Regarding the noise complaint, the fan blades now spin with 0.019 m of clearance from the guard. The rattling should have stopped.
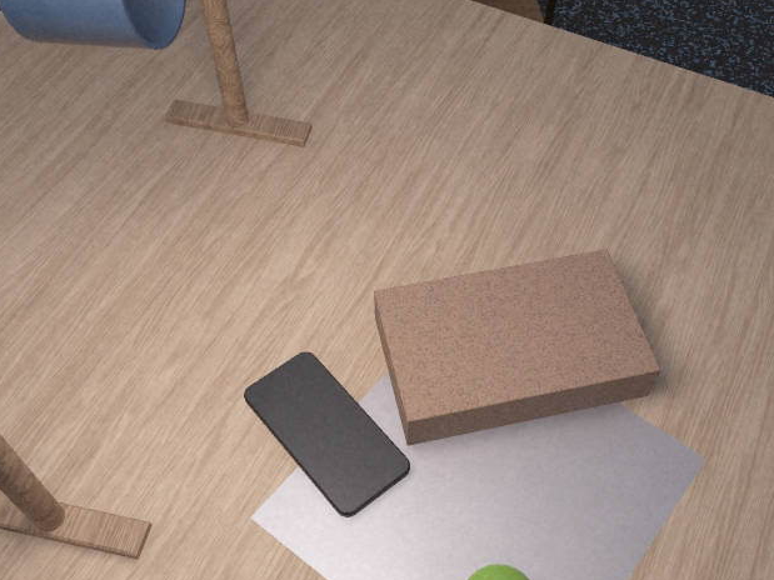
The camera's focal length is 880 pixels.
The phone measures 0.076 m across.
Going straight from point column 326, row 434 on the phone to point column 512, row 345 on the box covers 0.182 m.
